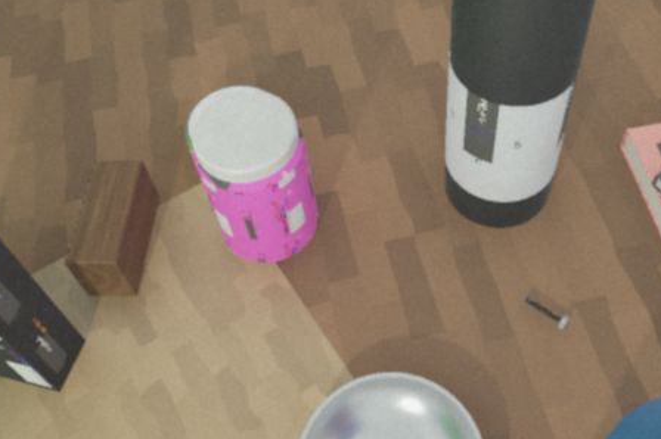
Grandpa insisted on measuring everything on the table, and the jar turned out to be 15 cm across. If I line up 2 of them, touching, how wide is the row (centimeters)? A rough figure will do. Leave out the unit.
30

